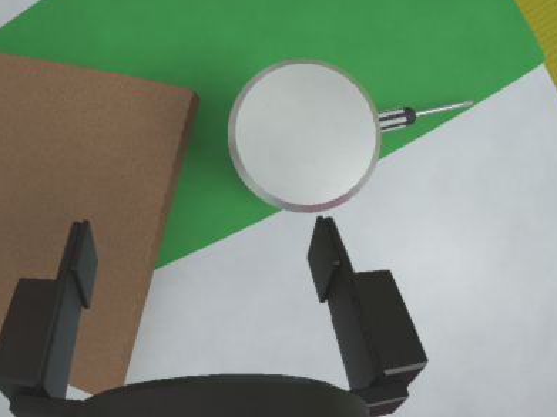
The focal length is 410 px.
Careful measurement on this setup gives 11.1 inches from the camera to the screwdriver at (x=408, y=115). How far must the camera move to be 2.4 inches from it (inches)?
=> 8.7 inches
